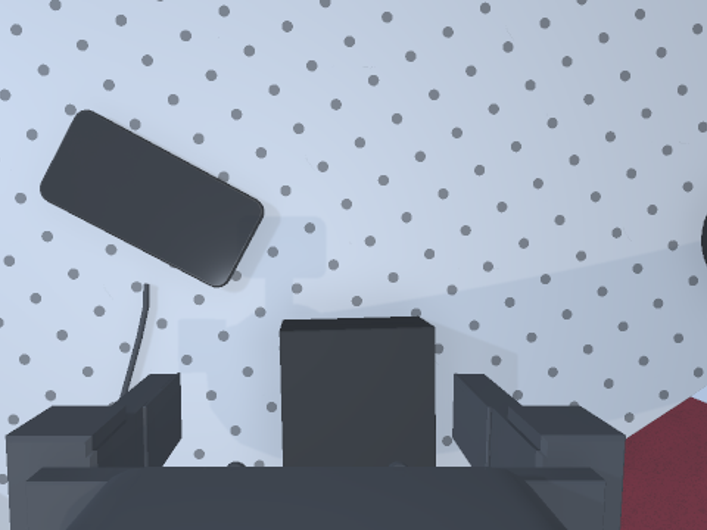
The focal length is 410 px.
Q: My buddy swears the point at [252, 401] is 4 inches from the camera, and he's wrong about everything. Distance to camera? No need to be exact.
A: 12 inches
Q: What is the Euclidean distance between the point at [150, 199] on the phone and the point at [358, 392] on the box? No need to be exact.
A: 8 inches
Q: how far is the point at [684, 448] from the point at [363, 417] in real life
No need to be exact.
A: 25 inches
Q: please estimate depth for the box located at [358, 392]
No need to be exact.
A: 10 inches
